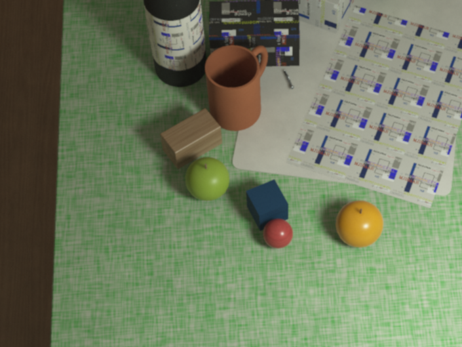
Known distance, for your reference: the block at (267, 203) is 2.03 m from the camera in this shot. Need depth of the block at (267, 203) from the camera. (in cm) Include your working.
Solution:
Depth = 203.0 cm (from the question)
Answer: 203.0 cm
